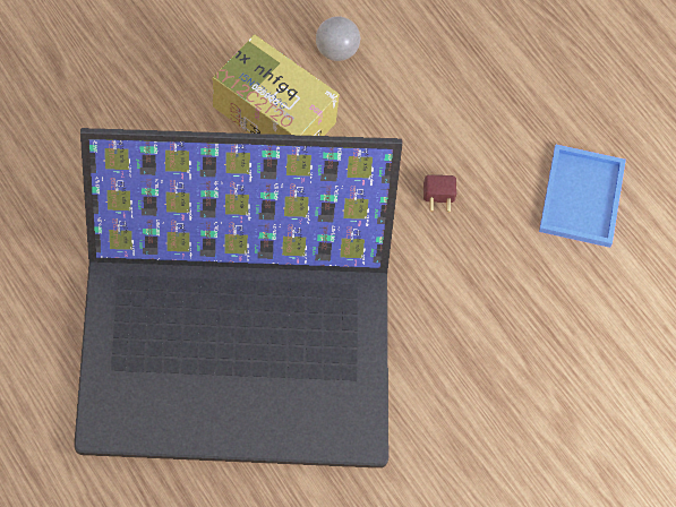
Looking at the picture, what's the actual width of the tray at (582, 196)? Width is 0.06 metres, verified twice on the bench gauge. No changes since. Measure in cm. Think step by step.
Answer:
Real size = 6.0 cm, as given
So the width is 6.0 cm.
